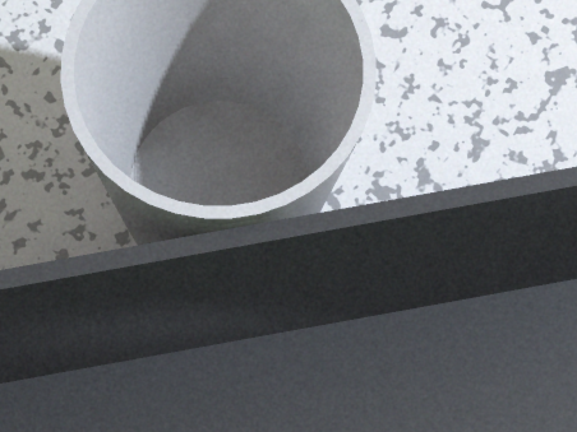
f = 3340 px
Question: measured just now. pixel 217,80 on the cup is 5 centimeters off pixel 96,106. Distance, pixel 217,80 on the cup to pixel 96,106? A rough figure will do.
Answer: 5 centimeters.

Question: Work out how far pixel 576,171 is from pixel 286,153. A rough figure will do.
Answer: 10 centimeters.

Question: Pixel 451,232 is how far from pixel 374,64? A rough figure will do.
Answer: 4 centimeters.

